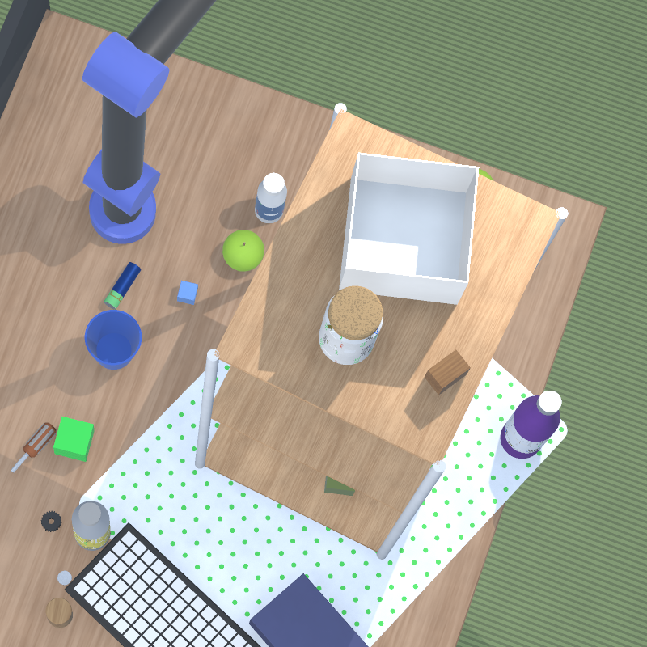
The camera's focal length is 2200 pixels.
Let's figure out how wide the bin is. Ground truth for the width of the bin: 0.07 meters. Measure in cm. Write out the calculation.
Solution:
Physical span = 7.0 cm (as stated)
There's nothing to calculate: the width is 7.0 cm.
